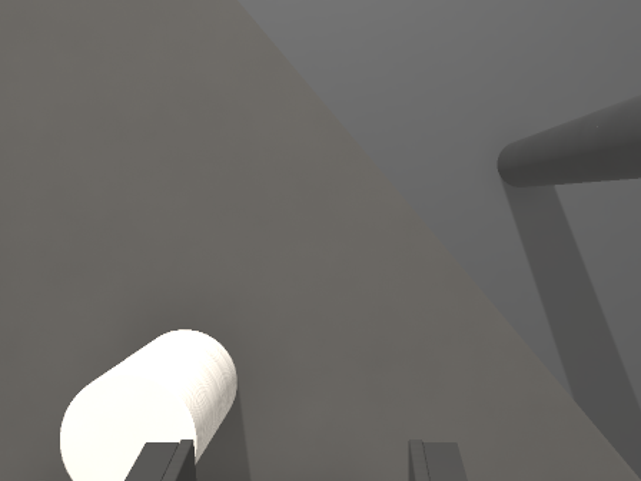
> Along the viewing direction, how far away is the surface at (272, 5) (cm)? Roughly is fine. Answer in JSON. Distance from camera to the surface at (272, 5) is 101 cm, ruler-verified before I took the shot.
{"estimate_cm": 101}
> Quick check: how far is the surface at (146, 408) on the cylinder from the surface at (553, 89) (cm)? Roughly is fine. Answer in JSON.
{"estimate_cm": 93}
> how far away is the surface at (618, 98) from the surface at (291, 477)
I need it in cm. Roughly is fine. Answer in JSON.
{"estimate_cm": 90}
